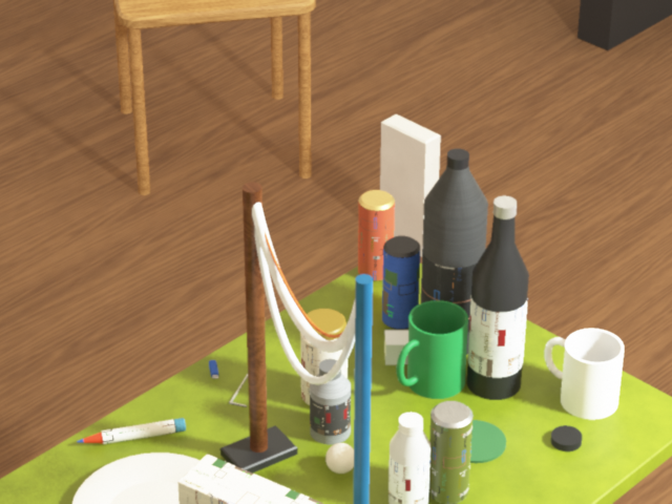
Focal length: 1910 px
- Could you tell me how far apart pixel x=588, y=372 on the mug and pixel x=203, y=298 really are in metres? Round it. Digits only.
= 1.7
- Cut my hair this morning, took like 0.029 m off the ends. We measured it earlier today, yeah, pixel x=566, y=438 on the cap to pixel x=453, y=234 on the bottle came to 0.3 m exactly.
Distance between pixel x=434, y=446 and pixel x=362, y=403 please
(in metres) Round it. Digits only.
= 0.2
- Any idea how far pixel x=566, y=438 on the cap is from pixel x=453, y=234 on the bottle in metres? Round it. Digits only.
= 0.3
